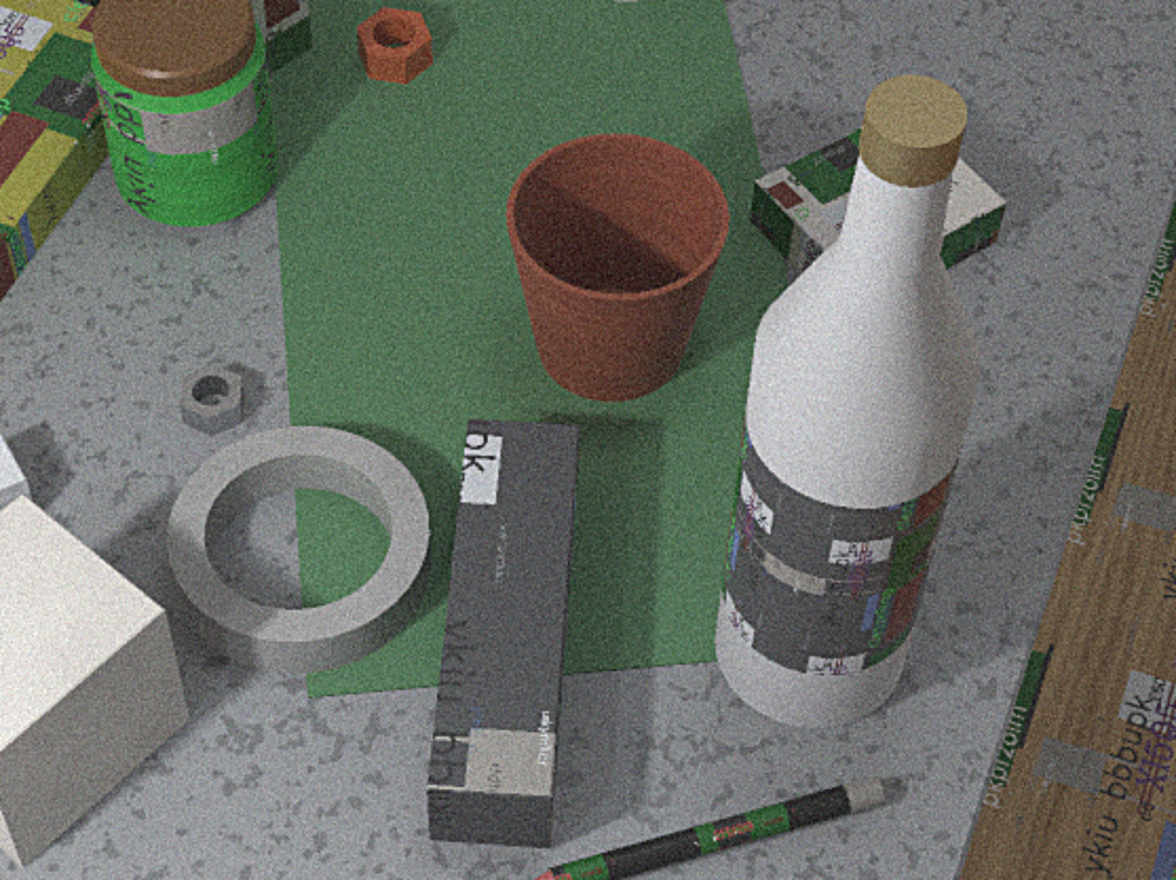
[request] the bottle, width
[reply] 2.9 in
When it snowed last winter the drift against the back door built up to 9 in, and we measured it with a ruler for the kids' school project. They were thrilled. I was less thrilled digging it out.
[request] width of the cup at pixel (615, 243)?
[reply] 3.3 in
